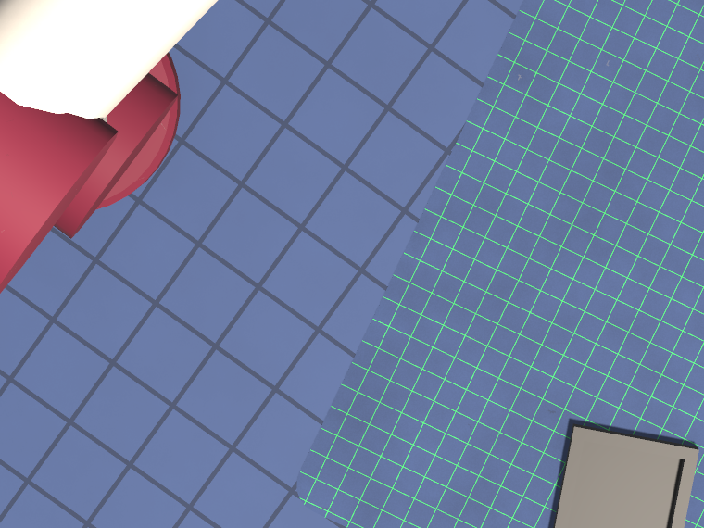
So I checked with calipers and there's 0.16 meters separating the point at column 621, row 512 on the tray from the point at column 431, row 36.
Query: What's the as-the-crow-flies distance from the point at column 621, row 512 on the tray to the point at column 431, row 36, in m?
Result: 0.16
